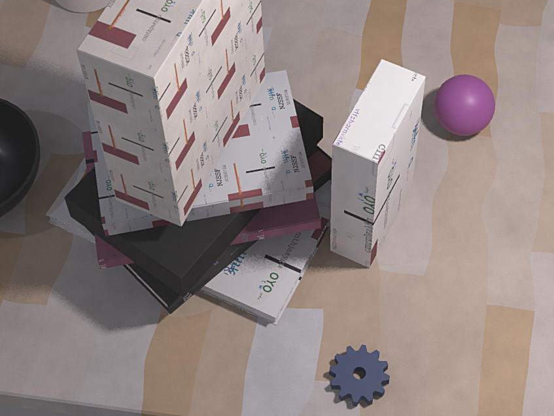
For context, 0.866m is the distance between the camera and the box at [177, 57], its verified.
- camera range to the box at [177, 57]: 0.866m
